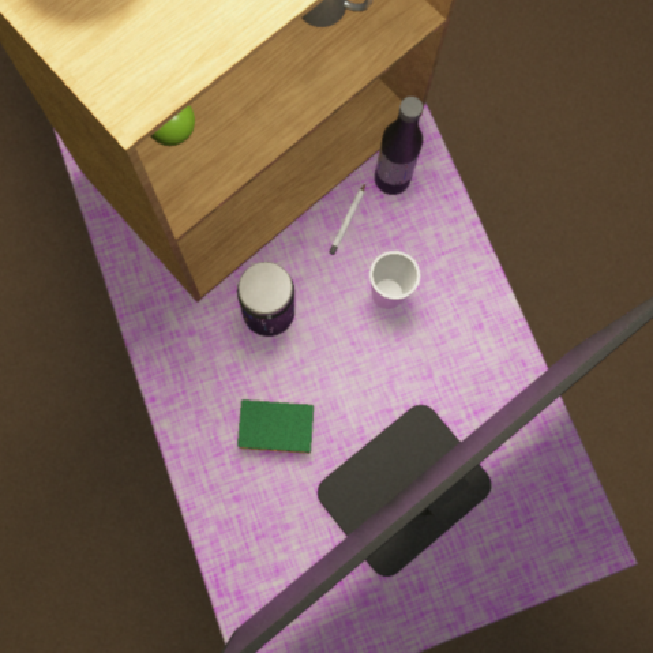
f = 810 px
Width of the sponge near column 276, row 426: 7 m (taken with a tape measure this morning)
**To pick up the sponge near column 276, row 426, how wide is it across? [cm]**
It looks closer to 7 centimeters, so I'd double-check that 7 m.

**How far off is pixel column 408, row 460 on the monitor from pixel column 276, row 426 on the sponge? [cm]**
about 20 centimeters

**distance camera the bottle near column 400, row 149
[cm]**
about 116 centimeters

